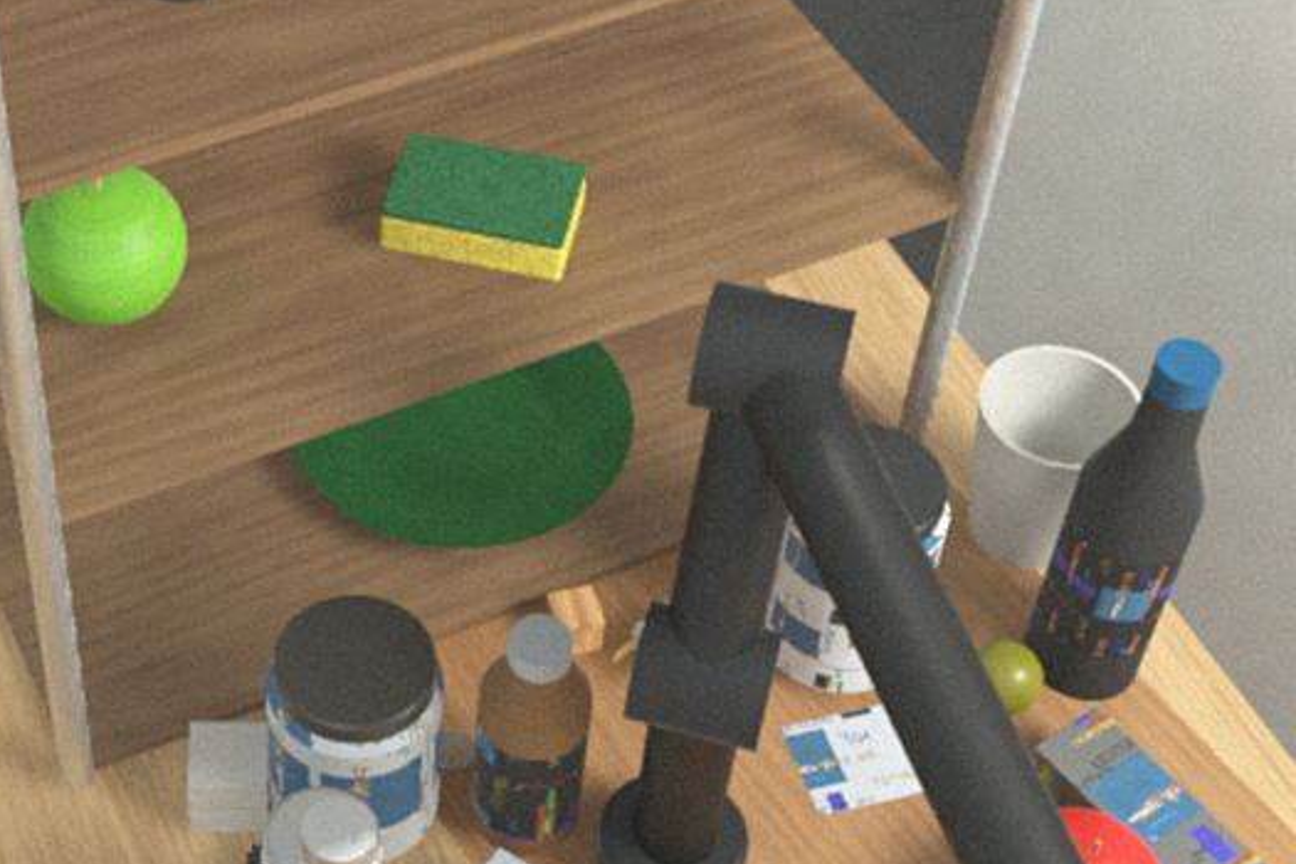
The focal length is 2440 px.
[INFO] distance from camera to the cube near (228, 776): 120.6 cm.
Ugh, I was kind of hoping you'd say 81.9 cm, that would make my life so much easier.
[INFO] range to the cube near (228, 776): 120.6 cm.
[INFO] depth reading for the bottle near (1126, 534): 118 cm.
